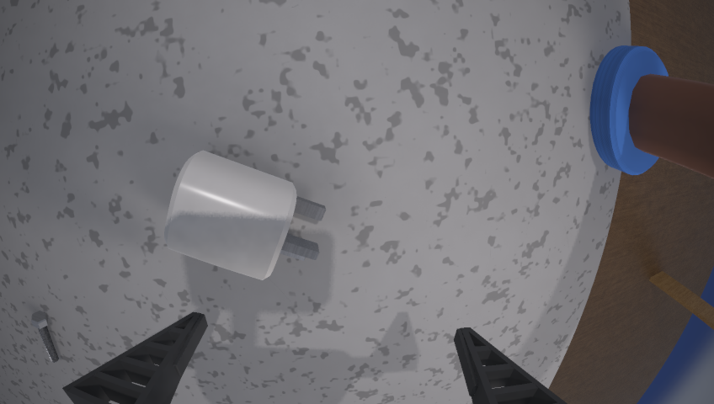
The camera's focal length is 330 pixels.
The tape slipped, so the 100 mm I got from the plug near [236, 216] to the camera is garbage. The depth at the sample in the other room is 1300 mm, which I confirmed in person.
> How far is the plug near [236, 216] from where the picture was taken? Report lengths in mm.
114 mm
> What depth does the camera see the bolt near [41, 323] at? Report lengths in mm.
140 mm
